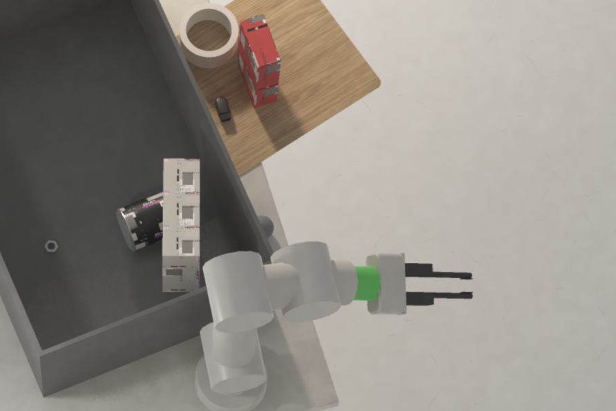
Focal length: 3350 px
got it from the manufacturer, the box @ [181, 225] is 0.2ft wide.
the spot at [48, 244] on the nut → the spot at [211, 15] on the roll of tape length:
1.7ft
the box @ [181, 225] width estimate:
0.2ft
